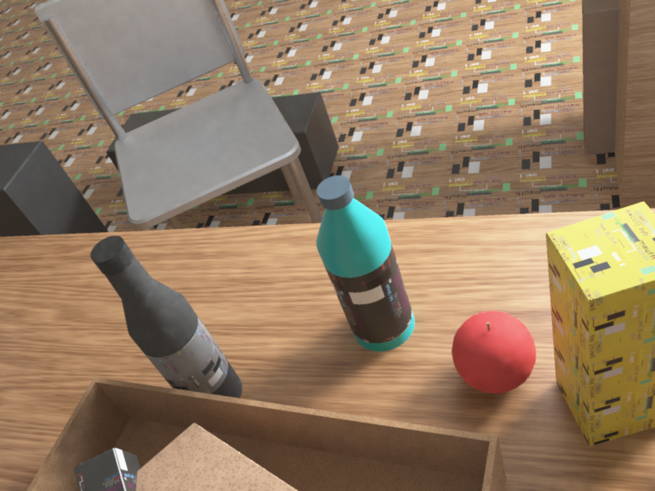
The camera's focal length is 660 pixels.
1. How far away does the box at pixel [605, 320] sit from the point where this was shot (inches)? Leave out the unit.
17.3
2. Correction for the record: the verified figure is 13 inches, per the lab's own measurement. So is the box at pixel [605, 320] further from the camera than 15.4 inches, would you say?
No
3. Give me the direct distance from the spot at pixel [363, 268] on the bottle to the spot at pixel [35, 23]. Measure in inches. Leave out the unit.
120.3
